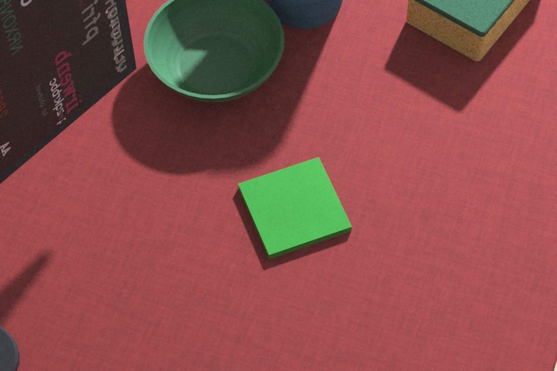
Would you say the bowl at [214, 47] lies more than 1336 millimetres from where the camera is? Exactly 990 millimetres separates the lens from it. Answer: No.
